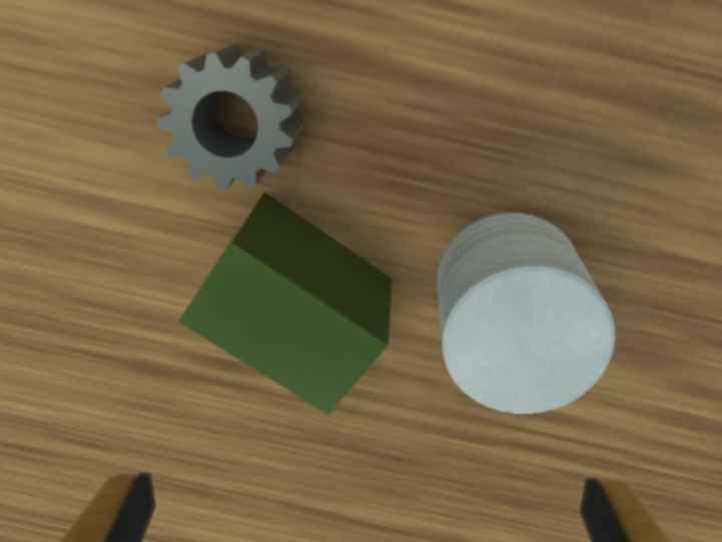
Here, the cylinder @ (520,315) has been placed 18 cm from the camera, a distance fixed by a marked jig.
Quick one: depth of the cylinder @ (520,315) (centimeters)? No need to estimate: it's 18 cm.
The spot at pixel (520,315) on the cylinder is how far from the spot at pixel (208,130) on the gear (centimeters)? It comes to 10.3 cm.
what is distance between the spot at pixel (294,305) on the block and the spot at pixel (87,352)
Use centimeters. Straight line: 10.5 cm.
